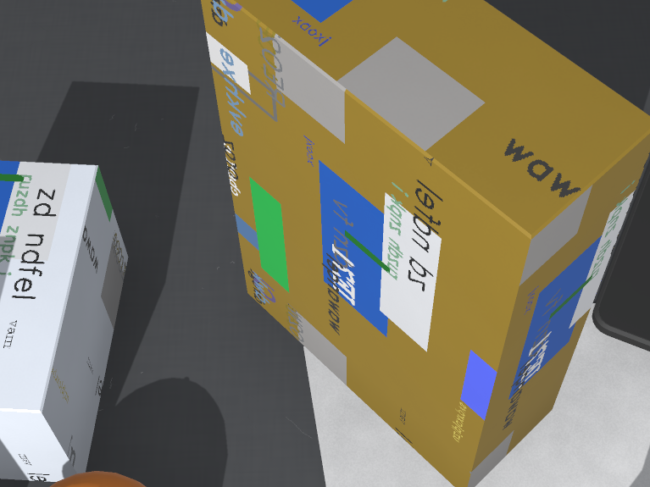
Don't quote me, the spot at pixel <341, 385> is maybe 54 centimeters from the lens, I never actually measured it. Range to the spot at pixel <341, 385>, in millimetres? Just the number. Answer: 516
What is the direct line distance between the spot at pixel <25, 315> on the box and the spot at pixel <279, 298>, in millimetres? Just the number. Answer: 117
